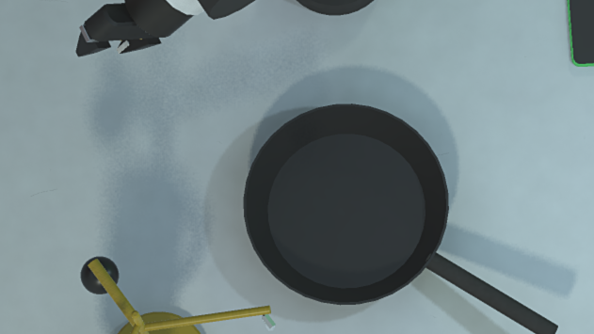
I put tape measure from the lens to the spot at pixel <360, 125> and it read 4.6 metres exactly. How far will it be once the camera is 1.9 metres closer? That comes to 2.7 metres.
